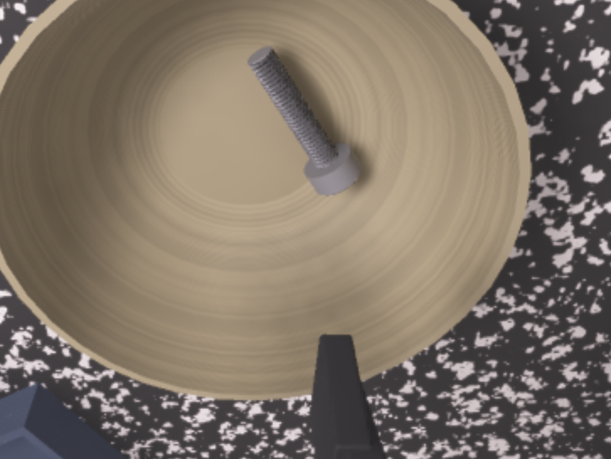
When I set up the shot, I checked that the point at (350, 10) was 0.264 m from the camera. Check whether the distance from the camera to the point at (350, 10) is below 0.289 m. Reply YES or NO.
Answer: YES
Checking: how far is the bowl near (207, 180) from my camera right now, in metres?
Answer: ~0.331 m
